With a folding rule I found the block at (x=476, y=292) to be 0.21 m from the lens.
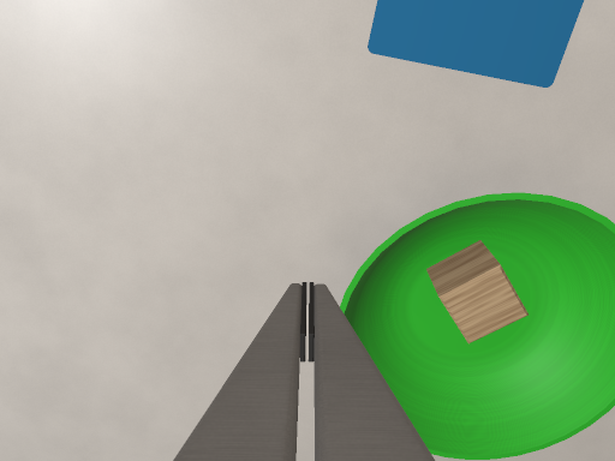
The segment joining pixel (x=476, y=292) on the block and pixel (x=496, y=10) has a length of 0.13 m.
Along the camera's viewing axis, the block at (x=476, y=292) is 0.21 m out.
